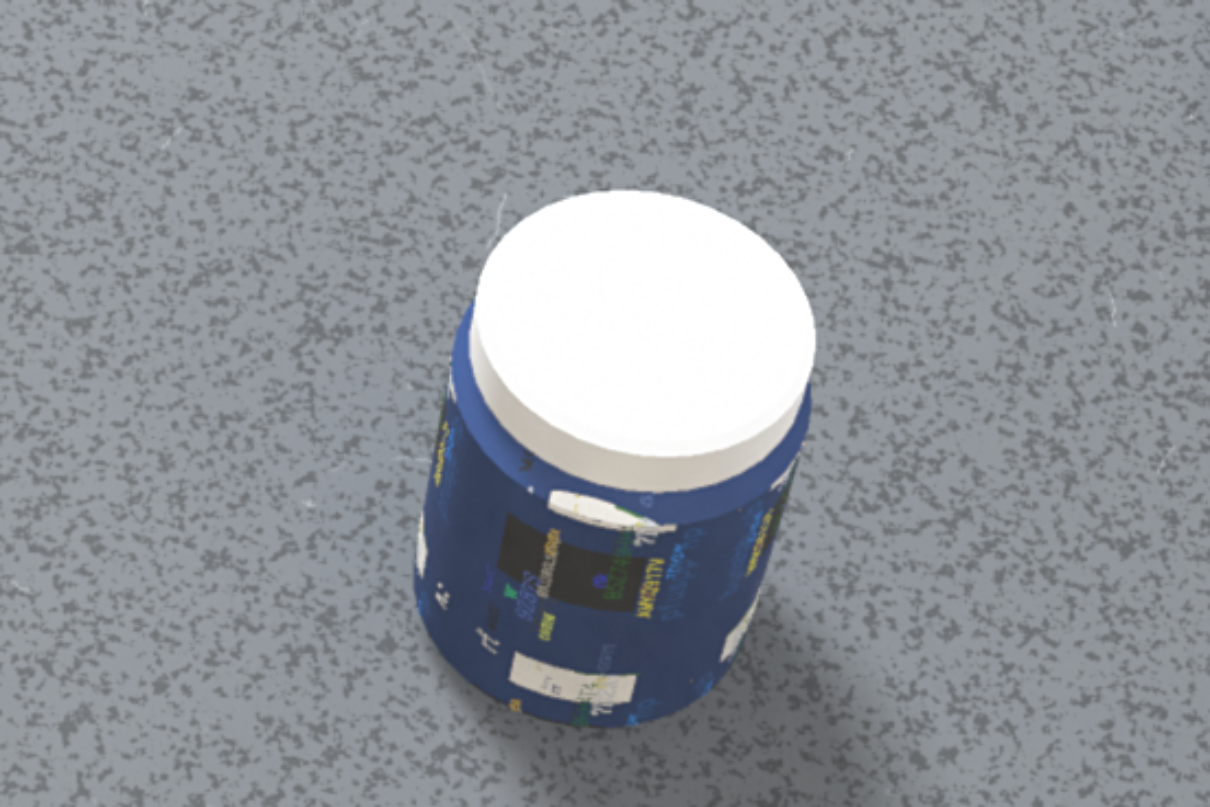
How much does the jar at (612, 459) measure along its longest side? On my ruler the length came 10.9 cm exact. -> 10.9 cm.
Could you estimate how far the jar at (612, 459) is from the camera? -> About 76.2 cm.
